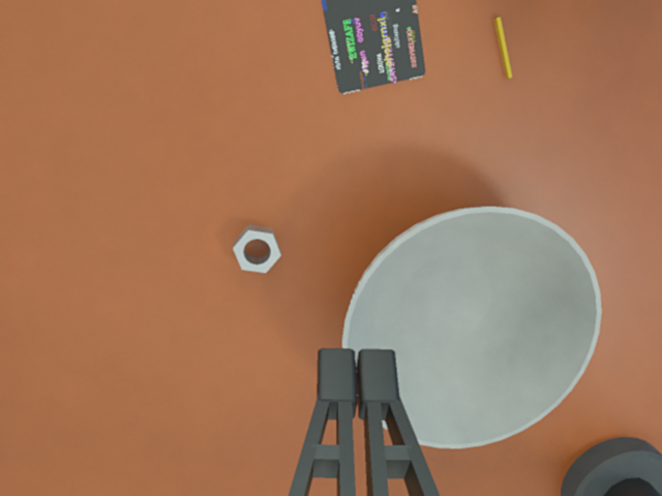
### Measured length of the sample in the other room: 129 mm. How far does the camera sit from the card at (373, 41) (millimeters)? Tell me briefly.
320 mm.

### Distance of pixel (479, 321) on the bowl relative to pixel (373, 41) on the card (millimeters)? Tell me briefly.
About 200 mm.

